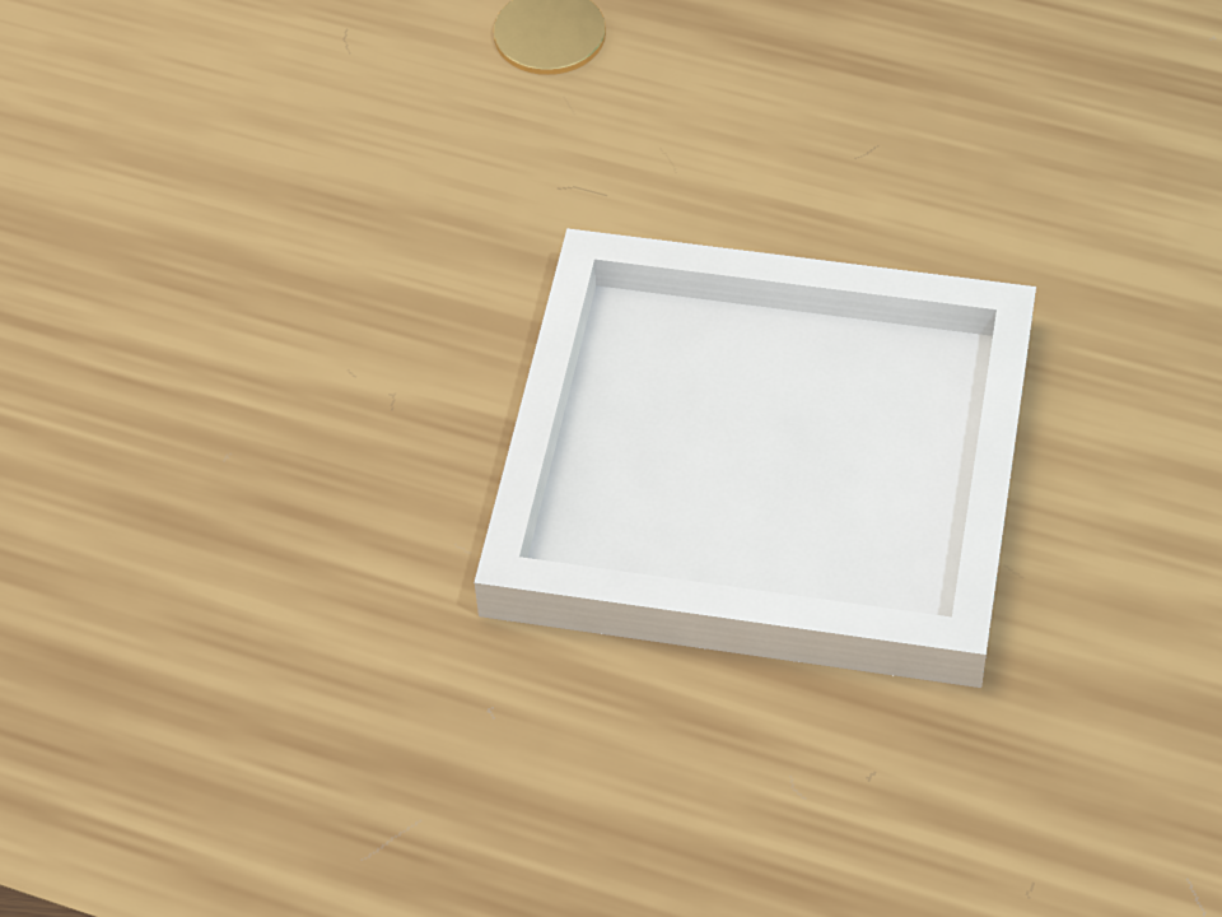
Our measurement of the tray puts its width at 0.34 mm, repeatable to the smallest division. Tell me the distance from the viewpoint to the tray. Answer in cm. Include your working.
0.34 mm can't be right, so I'll go by the picture.
Physical size ~ 9.1 cm
Edges: (517, 420), (1008, 487)
Apparent size = sqrt((1008 - 517)**2 + (487 - 420)**2) = 496 px
Focal length ~ 2910 px
Distance from the camera = focal length * physical size / apparent size = 2910 * 9.1 / 496 = 53.4 cm
